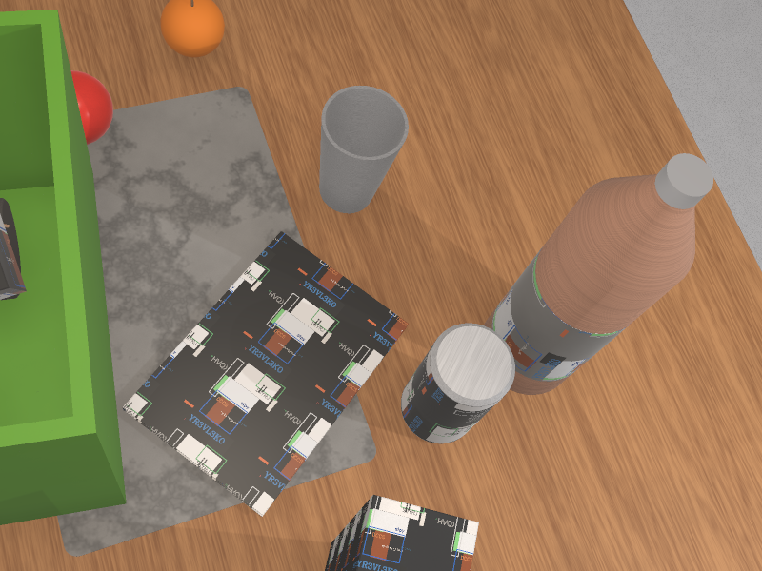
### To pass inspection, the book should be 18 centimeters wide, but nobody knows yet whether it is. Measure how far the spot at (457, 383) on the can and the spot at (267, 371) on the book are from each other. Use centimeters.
about 17.9 centimeters

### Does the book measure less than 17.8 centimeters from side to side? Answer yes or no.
yes

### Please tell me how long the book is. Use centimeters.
about 20.8 centimeters

